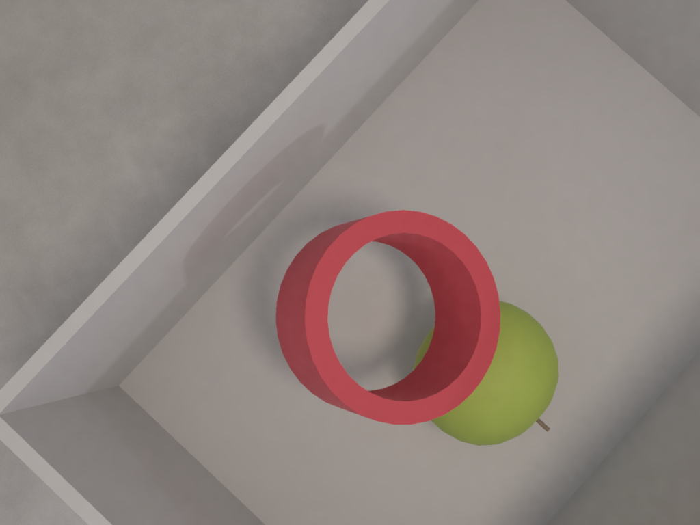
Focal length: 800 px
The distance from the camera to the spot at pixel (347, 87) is 39.2cm.
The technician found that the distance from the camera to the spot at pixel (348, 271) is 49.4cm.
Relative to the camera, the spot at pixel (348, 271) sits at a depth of 49.4cm.
